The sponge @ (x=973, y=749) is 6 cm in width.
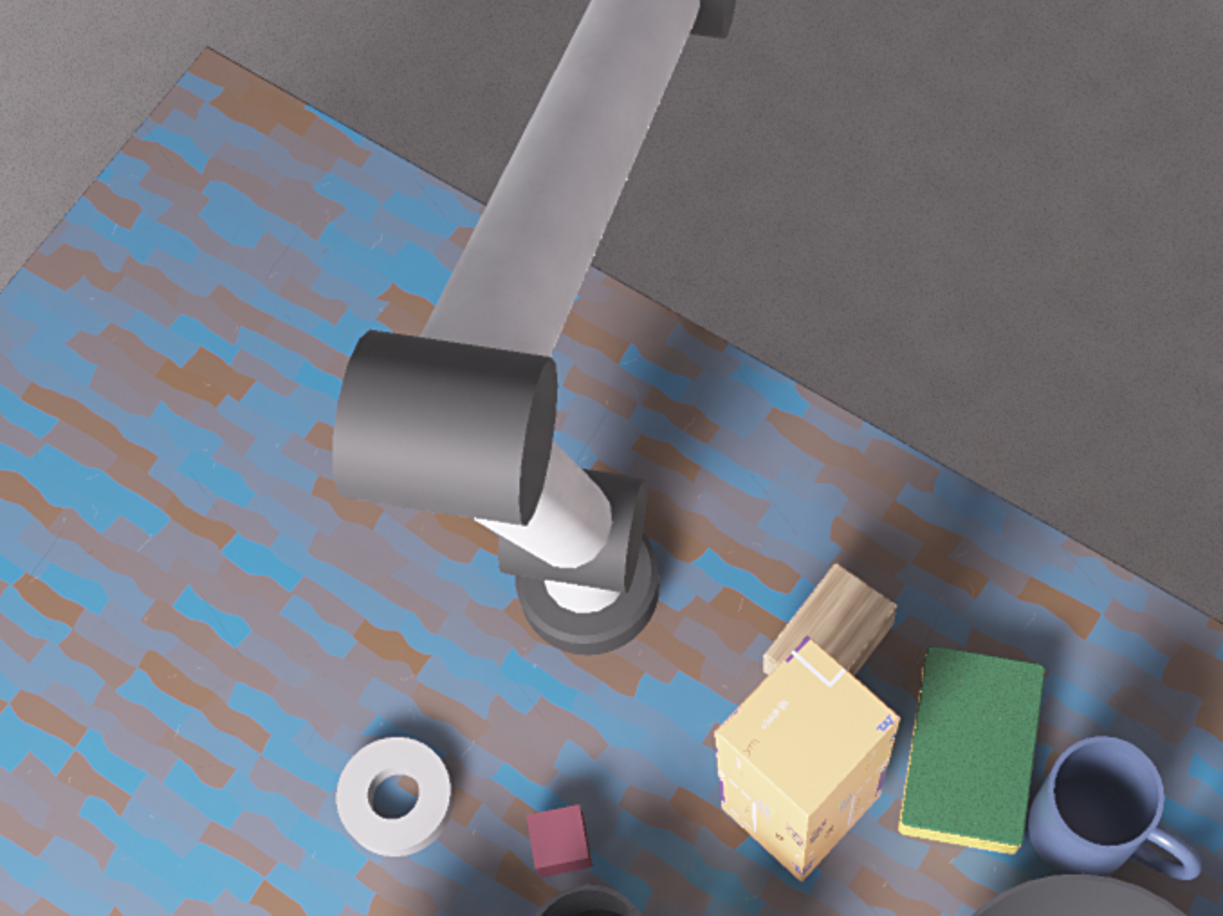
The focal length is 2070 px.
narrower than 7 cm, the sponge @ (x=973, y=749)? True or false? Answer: true
